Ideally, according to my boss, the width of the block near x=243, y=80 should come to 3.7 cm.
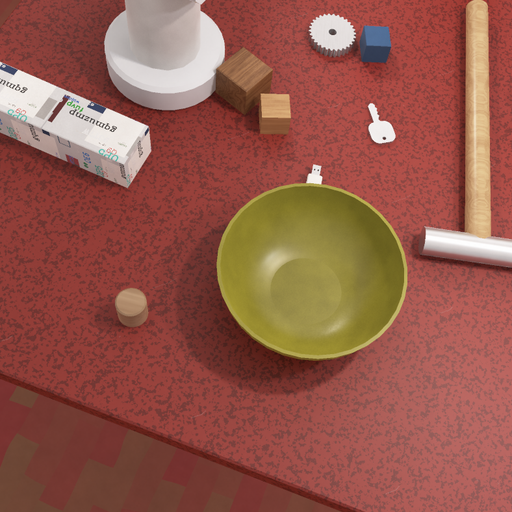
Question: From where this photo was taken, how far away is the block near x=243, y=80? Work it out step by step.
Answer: True size ≈ 4.6 cm
Edge pixels: (222, 64), (260, 93)
Apparent size = √((260 - 222)² + (93 - 64)²) = 48 px
Focal length ≈ 760 px
Distance from the camera = focal length × true size / apparent size = 760 × 4.6 / 48 = 72.8 cm
